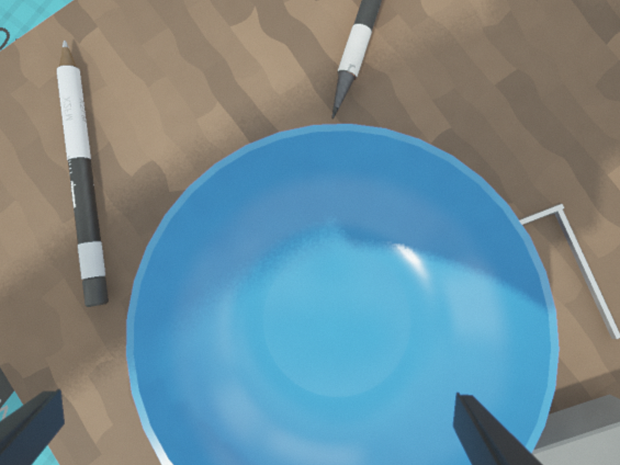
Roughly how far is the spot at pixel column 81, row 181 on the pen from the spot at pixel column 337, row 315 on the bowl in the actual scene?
Straight-line distance, the spot at pixel column 81, row 181 on the pen to the spot at pixel column 337, row 315 on the bowl: 14 centimeters.
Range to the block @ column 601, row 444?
The block @ column 601, row 444 has a depth from the camera of 18 centimeters.
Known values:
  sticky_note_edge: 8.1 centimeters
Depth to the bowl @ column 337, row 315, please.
The distance between the lens and the bowl @ column 337, row 315 is 22 centimeters.
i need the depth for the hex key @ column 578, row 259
Seen from the camera, the hex key @ column 578, row 259 lies at a depth of 21 centimeters.
